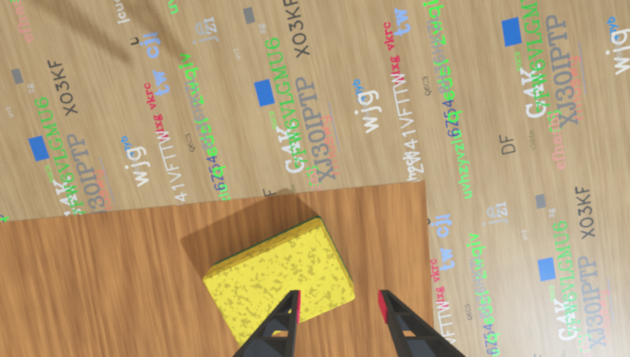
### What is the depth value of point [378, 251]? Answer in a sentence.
Relative to the camera, point [378, 251] sits at a depth of 312 mm.

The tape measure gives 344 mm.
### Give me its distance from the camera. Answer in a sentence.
The distance from the camera to point [378, 251] is 344 mm.

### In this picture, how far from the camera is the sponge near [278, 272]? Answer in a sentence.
The distance between the lens and the sponge near [278, 272] is 315 mm.

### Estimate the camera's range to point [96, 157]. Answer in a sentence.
The camera is separated from point [96, 157] by 339 mm.

